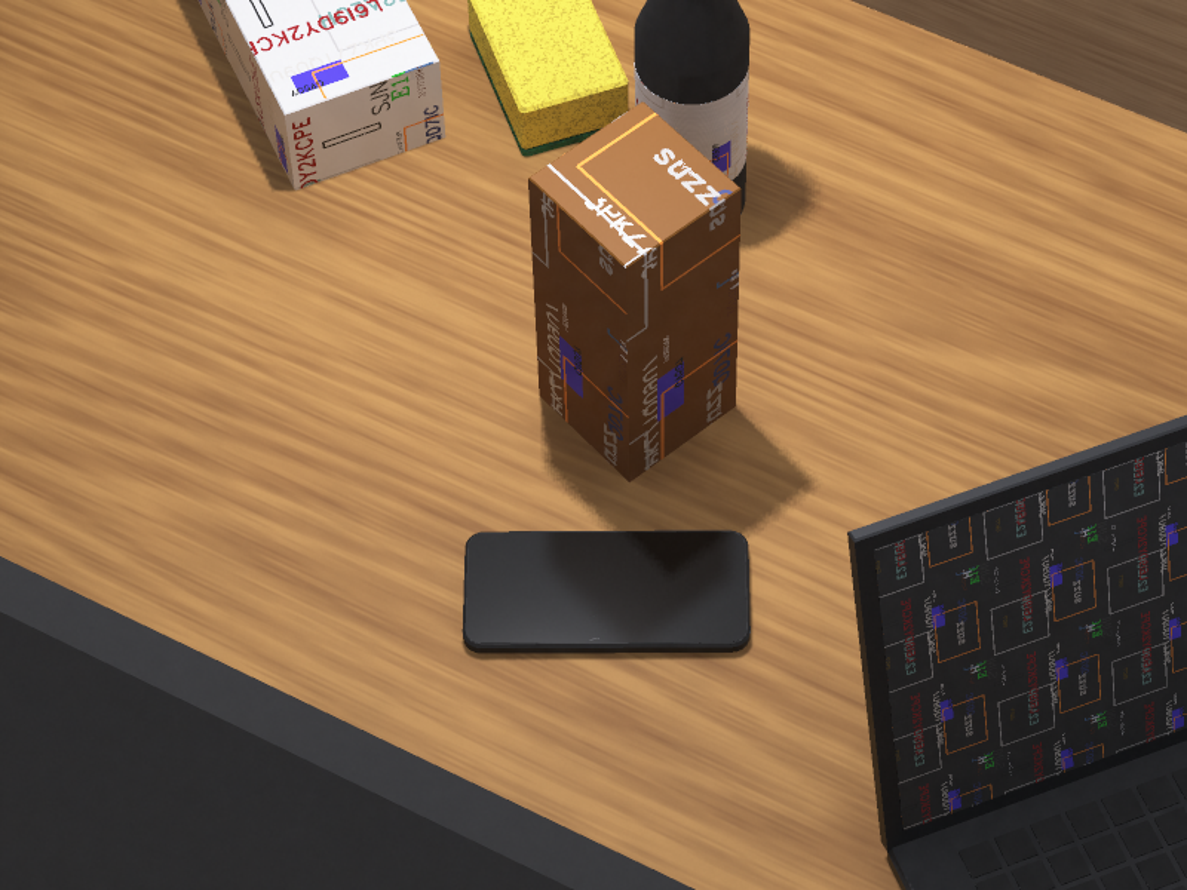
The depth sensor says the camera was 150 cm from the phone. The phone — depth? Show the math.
Distance from the camera = 150.0 cm (as stated)
Answer: 150.0 cm
